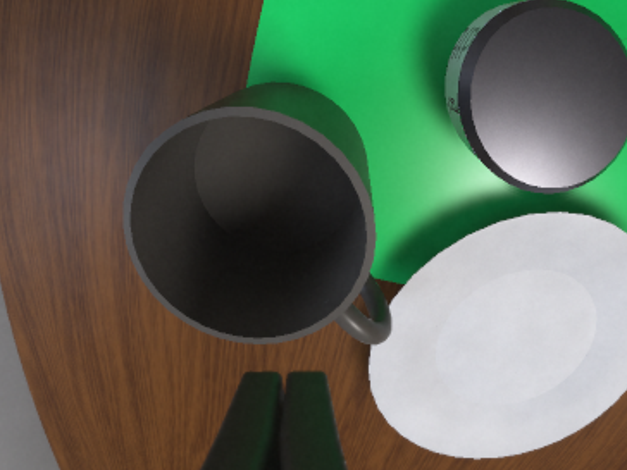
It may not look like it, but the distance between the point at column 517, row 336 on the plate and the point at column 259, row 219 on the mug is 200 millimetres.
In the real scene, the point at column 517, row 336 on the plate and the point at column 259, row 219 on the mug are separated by 200 millimetres, point to point.
